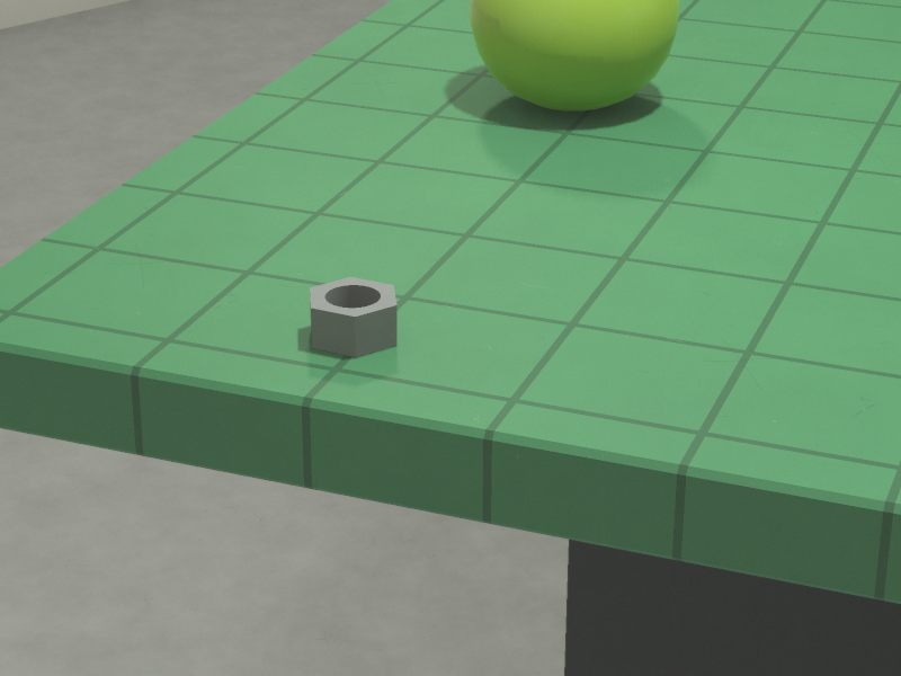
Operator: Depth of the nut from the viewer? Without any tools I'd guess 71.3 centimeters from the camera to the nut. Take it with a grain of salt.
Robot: 60.5 centimeters.
